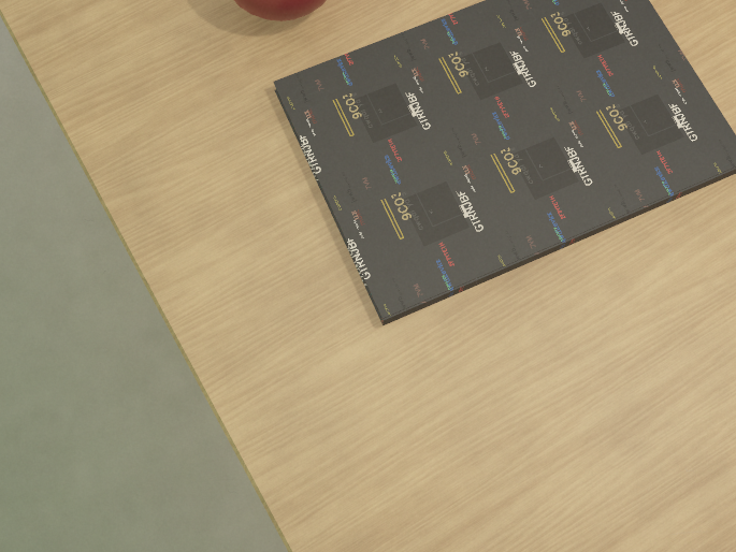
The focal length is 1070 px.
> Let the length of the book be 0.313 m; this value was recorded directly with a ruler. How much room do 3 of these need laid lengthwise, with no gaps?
0.939 m
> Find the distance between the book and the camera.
0.836 m
